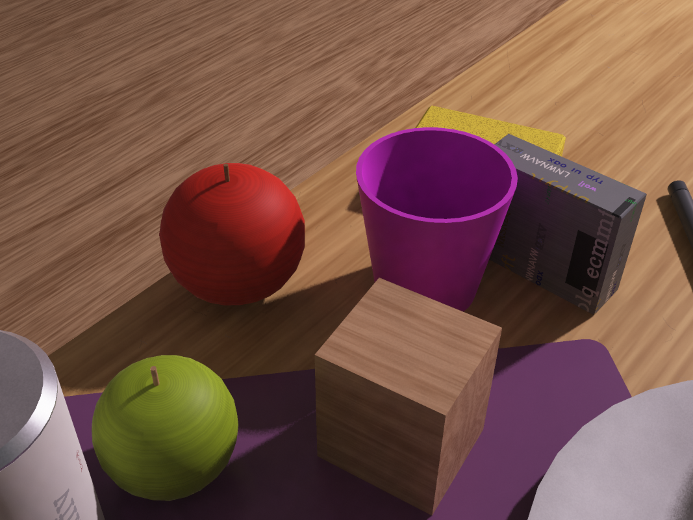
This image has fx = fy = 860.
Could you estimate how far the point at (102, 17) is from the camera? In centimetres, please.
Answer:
The point at (102, 17) sits 236.4 centimeters from the camera.
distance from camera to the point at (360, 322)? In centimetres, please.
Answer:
In camera coordinates, the point at (360, 322) has a depth of 37.8 centimeters.
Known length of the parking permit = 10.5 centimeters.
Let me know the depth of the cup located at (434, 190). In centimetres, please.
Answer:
Seen from the camera, the cup located at (434, 190) lies at a depth of 49.9 centimeters.
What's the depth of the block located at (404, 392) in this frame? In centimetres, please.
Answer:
The camera depth at the block located at (404, 392) is 34.9 centimeters.
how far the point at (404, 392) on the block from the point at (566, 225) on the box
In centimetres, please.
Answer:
The 3D distance between the point at (404, 392) on the block and the point at (566, 225) on the box comes to 16.8 centimeters.
